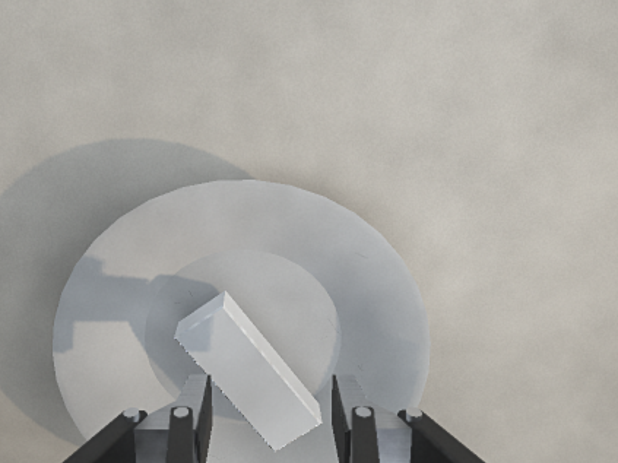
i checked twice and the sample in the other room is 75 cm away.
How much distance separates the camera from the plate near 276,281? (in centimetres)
20.8 cm.
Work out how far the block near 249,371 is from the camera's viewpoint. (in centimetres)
Close to 20.3 cm.
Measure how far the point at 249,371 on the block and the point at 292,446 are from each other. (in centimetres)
~4.9 cm
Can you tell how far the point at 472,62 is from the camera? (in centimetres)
About 18.9 cm.
